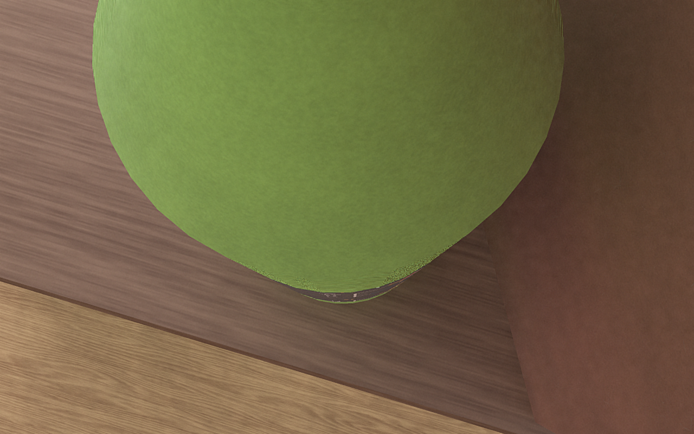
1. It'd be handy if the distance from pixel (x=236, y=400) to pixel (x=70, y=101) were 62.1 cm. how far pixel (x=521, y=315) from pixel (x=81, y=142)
22.2 cm
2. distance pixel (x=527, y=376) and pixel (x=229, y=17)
29.3 cm
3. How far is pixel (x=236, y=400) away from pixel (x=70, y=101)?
72.2 cm
